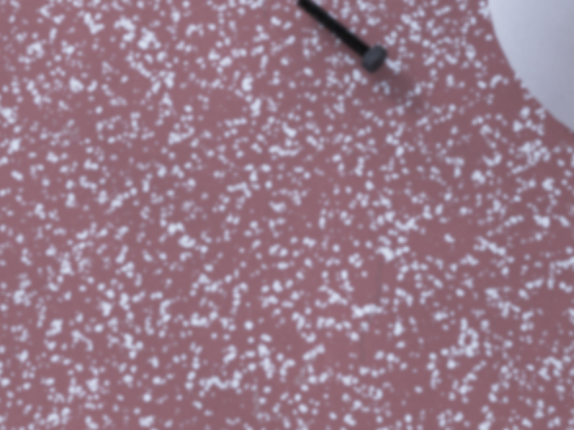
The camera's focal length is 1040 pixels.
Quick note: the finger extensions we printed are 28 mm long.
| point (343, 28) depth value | 202 mm |
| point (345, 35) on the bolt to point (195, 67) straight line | 31 mm |
